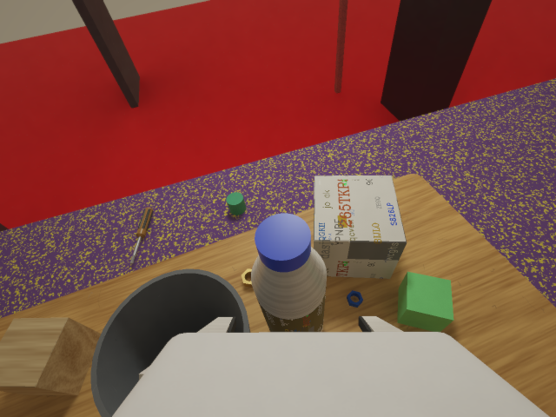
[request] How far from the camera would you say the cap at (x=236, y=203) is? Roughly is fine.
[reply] Around 34 cm.
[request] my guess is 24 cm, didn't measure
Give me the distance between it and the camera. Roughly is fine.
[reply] Around 34 cm.
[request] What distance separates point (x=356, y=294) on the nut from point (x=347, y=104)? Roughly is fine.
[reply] Around 184 cm.
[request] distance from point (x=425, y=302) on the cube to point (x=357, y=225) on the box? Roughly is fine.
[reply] Around 8 cm.
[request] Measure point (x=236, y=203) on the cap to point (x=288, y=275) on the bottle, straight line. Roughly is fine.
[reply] Around 20 cm.
